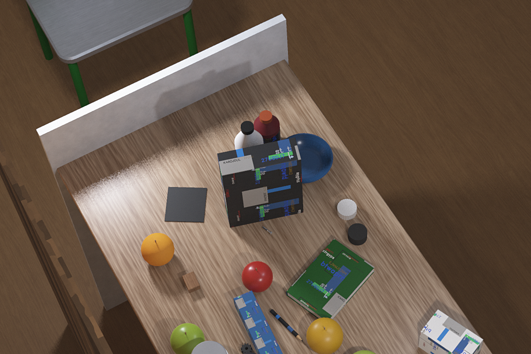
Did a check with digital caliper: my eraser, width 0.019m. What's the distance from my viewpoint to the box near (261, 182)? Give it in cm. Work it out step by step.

Physical span ≈ 17.9 cm
Edge pixels: (222, 190), (301, 174)
Apparent span = sqrt((301 - 222)^2 + (190 - 174)^2) = 81 px
Focal length ≈ 1240 px
Depth = focal length * physical span / apparent span = 1240 * 17.9 / 81 = 274.0 cm
